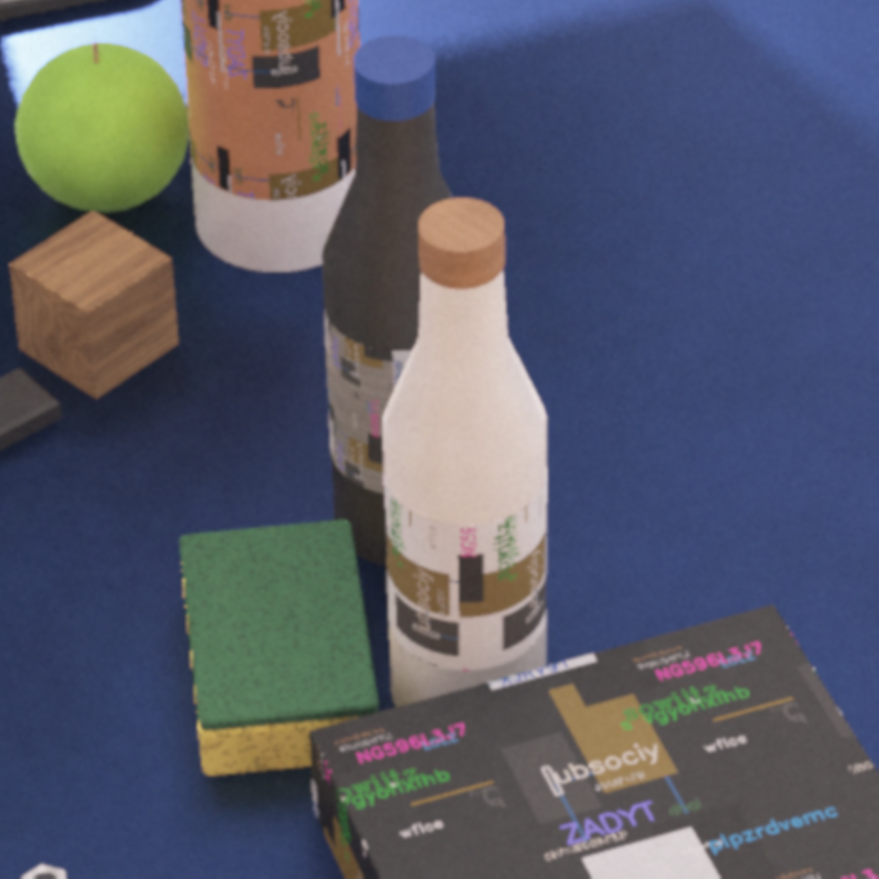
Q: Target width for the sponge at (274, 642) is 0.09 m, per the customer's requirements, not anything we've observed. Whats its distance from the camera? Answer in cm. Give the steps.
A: True size ≈ 6.8 cm
Opposite edges: (190, 656), (366, 637)
Size in pixels = √((366 - 190)² + (656 - 637)²) = 177 px
Focal length ≈ 3930 px
Depth = focal length × true size / size in pixels = 3930 × 6.8 / 177 = 151.0 cm
